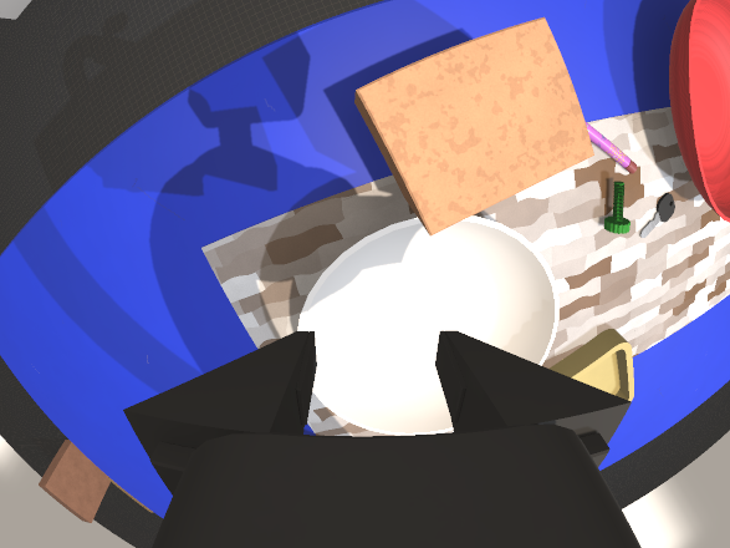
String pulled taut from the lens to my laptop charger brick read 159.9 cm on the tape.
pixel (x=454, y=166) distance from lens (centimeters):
10.9
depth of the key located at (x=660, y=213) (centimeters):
18.4
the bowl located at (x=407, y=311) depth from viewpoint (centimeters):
20.7
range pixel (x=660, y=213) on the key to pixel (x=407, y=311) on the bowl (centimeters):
21.3
